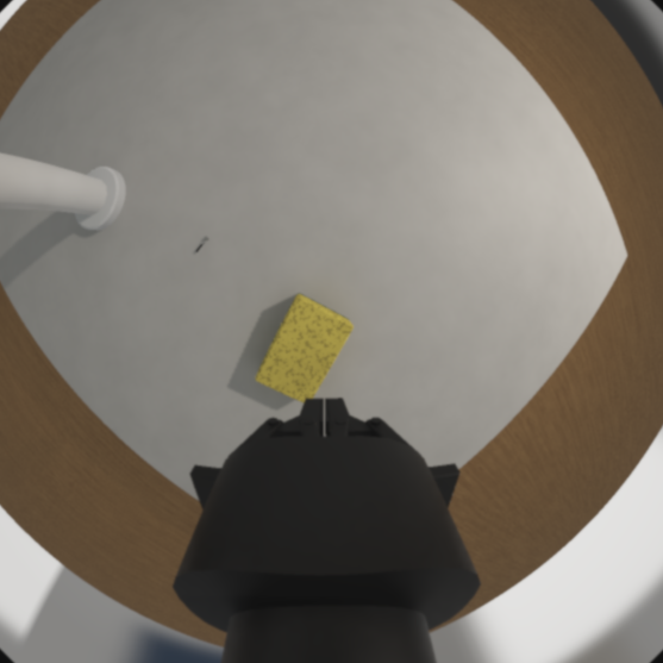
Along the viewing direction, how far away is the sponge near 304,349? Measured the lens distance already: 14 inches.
14 inches
